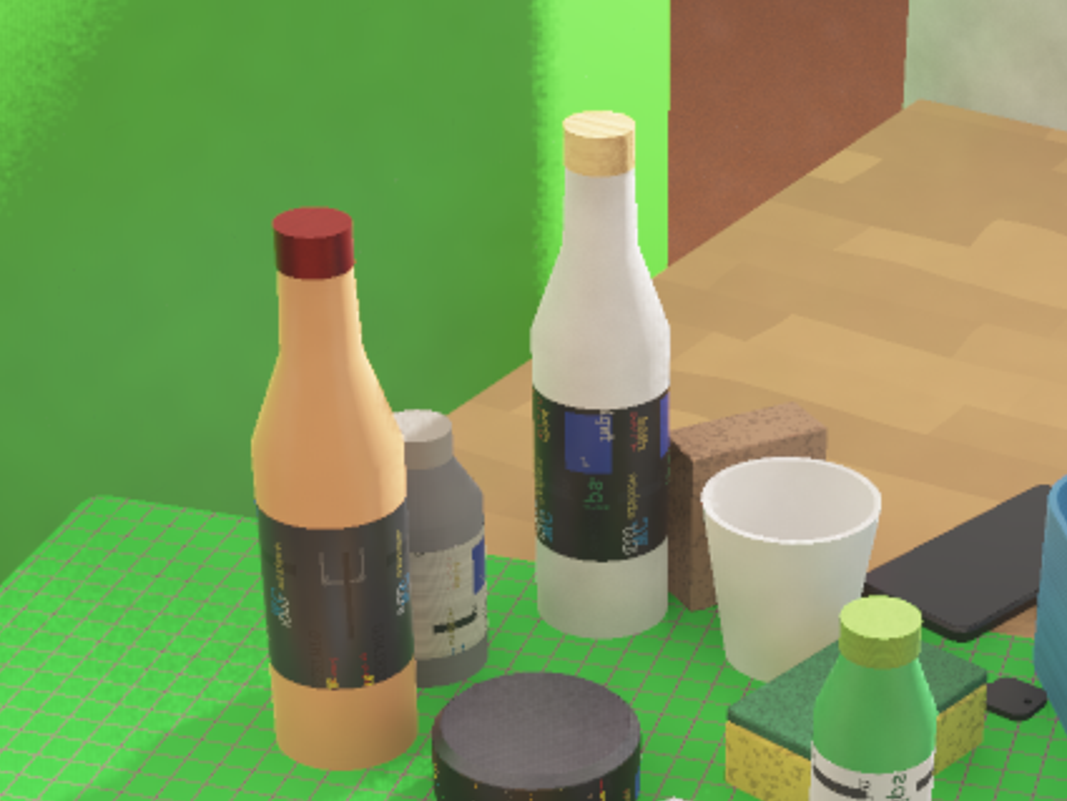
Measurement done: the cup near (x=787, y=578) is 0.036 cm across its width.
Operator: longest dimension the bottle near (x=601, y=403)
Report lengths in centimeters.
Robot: 23.5 cm
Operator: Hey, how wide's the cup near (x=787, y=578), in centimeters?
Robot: 0.036 cm can't be right. It looks like about 6.8 cm.
